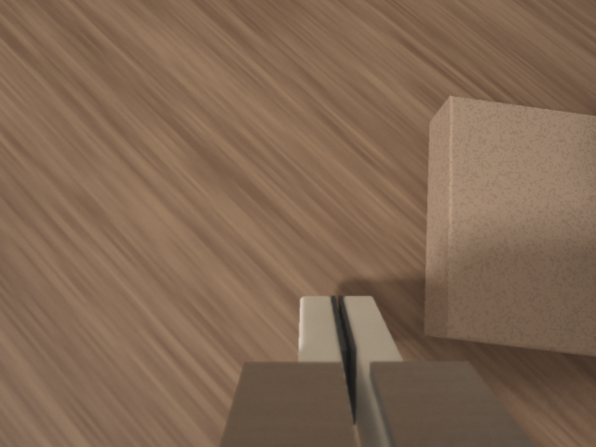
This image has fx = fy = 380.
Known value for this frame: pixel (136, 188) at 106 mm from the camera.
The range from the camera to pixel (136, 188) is 106 mm.
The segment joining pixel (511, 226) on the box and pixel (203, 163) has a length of 84 mm.
